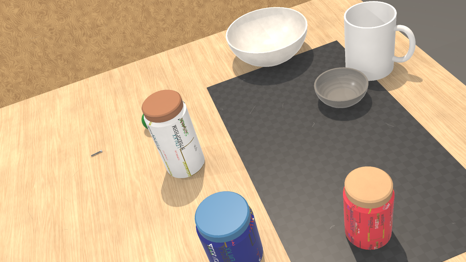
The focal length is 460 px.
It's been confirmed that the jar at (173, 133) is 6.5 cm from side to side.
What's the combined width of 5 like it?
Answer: 32.5 cm
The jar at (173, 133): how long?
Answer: approx. 15 cm
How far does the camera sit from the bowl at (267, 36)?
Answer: approx. 99.3 cm
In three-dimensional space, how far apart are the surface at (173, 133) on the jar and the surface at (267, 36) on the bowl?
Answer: approx. 40.5 cm
